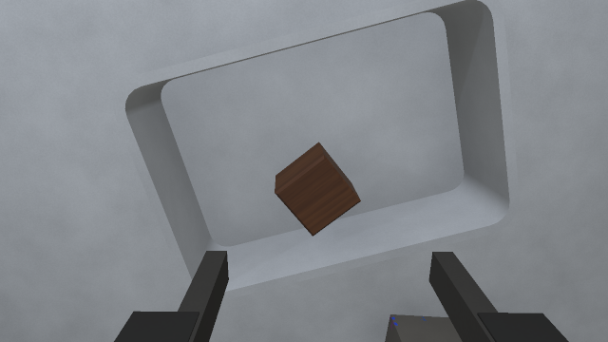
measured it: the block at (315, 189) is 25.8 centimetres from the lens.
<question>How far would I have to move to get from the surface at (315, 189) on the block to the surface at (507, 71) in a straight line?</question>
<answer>13.7 centimetres.</answer>
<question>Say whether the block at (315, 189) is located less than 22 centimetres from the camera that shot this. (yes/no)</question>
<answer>No.</answer>
